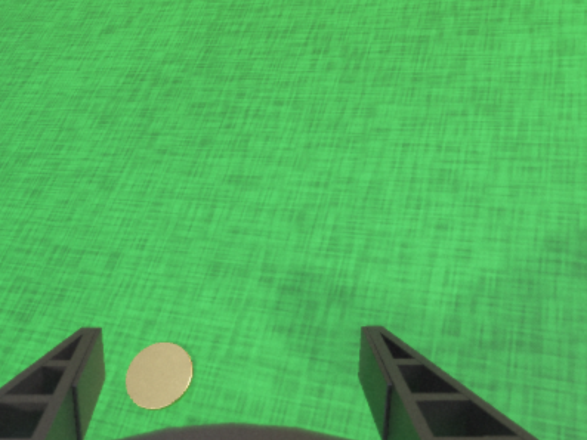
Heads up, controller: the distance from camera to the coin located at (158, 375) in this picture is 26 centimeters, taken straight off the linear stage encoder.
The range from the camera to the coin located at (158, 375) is 26 centimeters.
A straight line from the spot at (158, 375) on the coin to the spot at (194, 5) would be 25.8 centimeters long.
